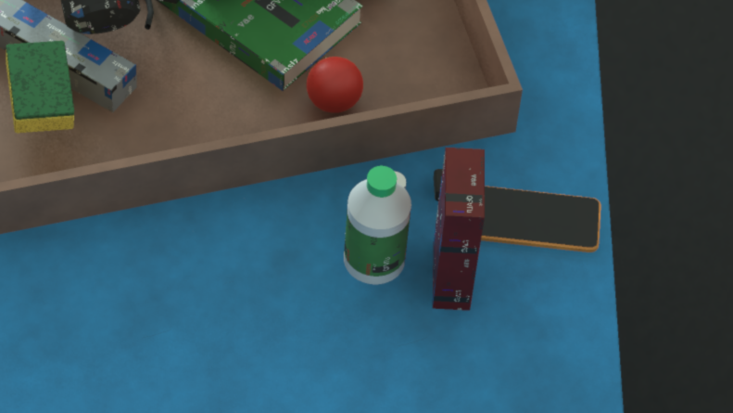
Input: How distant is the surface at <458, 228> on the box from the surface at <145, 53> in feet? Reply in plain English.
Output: In the real scene, the surface at <458, 228> on the box and the surface at <145, 53> are separated by 1.6 feet, point to point.
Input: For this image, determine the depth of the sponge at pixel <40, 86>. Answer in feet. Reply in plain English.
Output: The camera is separated from the sponge at pixel <40, 86> by 8.5 feet.
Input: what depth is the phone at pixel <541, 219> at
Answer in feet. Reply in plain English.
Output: The phone at pixel <541, 219> has a depth from the camera of 8.6 feet.
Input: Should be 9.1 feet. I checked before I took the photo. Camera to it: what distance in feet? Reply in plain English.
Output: The camera is separated from the phone at pixel <541, 219> by 9.1 feet.
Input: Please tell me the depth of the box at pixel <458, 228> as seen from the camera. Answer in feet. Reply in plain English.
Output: The box at pixel <458, 228> is at a depth of 8.5 feet.
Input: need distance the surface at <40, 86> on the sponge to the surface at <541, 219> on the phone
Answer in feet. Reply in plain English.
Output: Straight-line distance, the surface at <40, 86> on the sponge to the surface at <541, 219> on the phone: 1.9 feet.
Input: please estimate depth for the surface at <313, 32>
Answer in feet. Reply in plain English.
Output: The surface at <313, 32> is at a depth of 9.5 feet.
